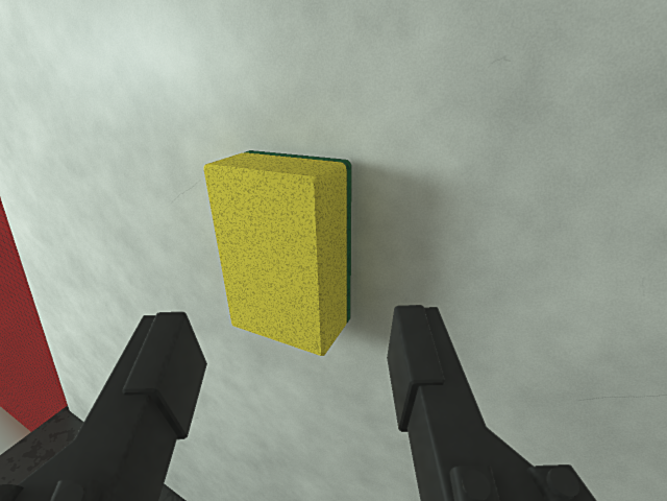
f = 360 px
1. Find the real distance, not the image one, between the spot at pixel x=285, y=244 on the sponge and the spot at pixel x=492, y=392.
About 151 millimeters.
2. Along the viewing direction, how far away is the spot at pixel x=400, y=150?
About 179 millimeters.
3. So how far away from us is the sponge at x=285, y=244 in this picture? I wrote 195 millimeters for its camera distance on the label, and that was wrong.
About 185 millimeters.
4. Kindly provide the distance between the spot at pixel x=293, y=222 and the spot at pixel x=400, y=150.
About 64 millimeters.
